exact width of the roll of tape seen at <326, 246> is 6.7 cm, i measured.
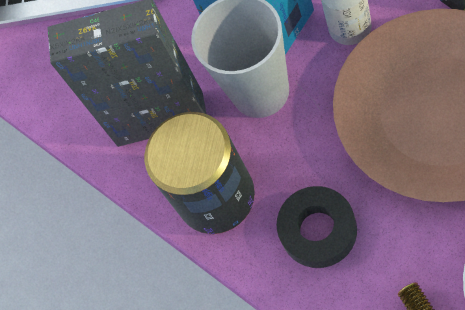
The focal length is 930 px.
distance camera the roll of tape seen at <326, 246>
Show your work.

Physical size ≈ 6.7 cm (your figure)
Edge pixels: (282, 244), (351, 209)
Apparent size = sqrt((351 - 282)^2 + (244 - 209)^2) = 77 px
Depth = focal length * physical size / apparent size = 930 * 6.7 / 77 = 80.9 cm
